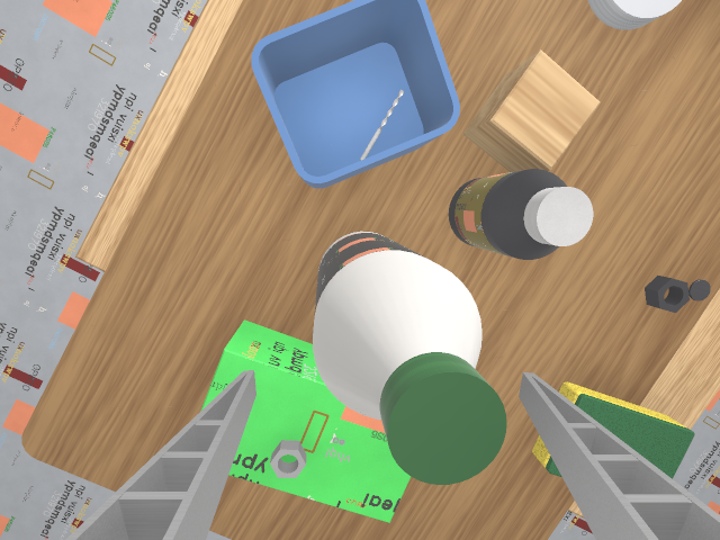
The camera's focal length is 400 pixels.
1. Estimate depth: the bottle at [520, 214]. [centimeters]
21.4 centimetres
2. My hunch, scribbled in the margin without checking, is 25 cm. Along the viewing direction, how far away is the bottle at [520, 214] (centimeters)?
21.4 centimetres
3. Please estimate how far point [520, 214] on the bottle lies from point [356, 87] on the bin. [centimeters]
14.8 centimetres
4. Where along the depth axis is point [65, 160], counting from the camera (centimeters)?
111.3 centimetres
